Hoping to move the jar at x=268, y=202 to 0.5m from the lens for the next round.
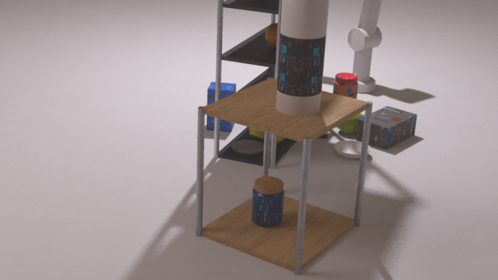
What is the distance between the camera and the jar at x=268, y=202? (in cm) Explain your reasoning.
Physical size ≈ 11.0 cm
Edge pixels: (266, 227), (269, 176)
Apparent size = sqrt((269 - 266)^2 + (227 - 176)^2) = 51 px
Focal length ≈ 780 px
Distance from the camera = focal length * physical size / apparent size = 780 * 11.0 / 51 = 168.2 cm
